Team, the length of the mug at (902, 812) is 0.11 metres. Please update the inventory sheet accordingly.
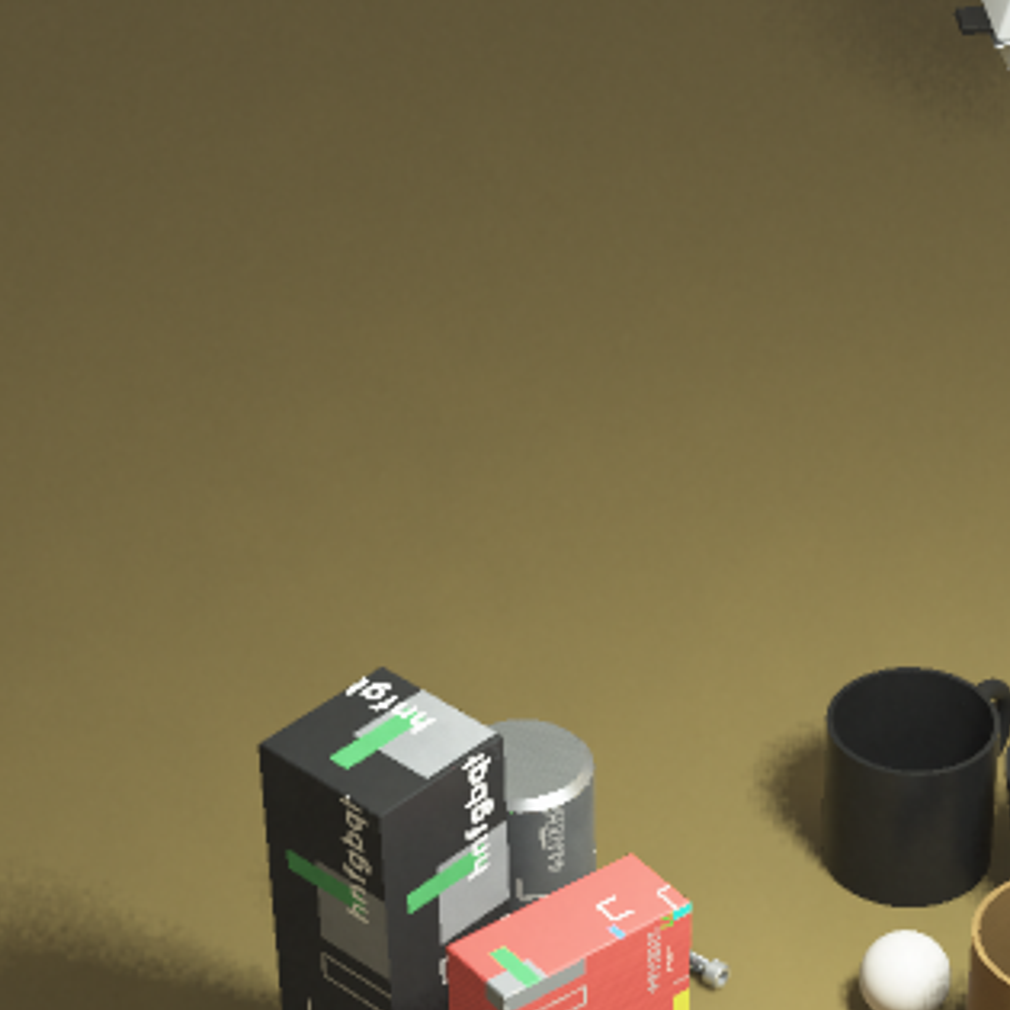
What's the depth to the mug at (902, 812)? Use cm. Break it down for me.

Actual span = 11.0 cm (given)
Edges: (888, 905), (928, 668)
Apparent span = √((928 - 888)² + (905 - 668)²) = 240 px
Focal length ≈ 3700 px
Distance from the camera = focal length × actual span / apparent span = 3700 × 11.0 / 240 = 169.6 cm
